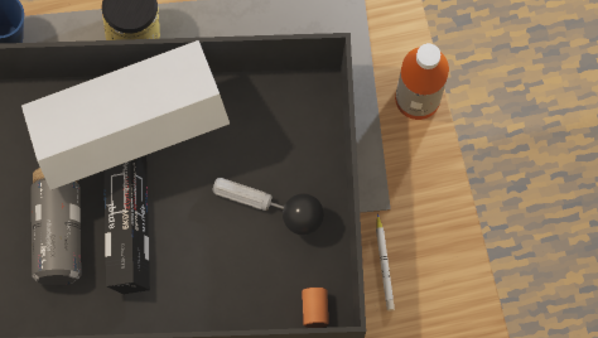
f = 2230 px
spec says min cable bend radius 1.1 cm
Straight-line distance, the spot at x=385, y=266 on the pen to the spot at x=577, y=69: 121 cm.
